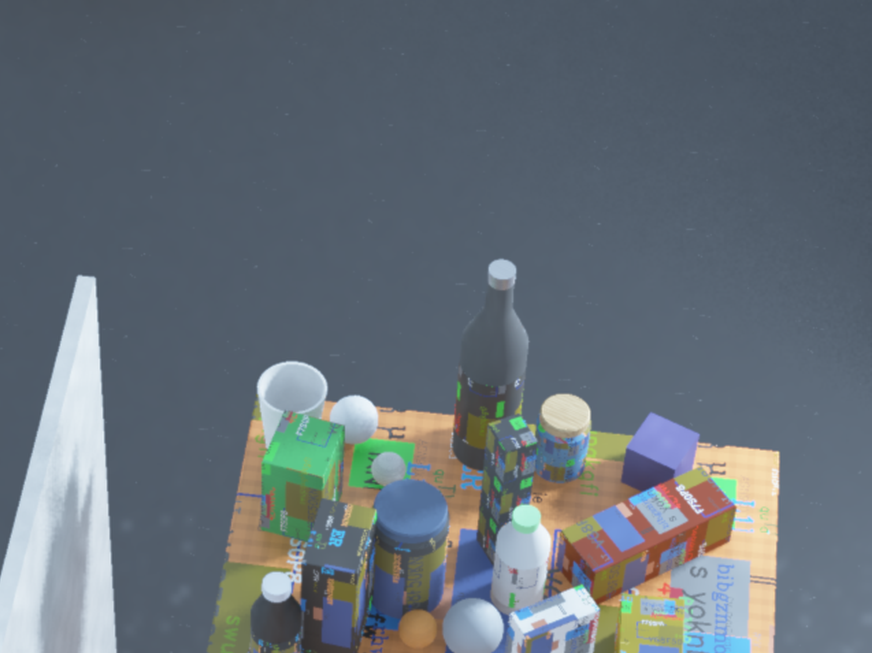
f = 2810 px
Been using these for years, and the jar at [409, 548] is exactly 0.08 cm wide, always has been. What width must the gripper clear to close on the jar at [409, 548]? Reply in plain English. About 0.08 meters, going by the photo. Is 0.08 cm a typo?
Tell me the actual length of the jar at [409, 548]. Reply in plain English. close to 0.15 meters
